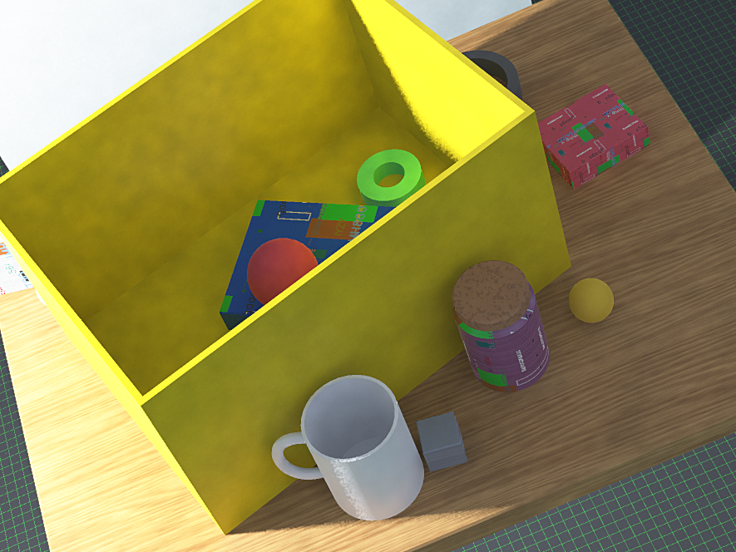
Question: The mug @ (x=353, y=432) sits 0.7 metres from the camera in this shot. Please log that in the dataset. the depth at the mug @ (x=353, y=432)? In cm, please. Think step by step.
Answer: Distance from the camera = 70.0 cm (your figure)
There's nothing to calculate: the depth is 70.0 cm.
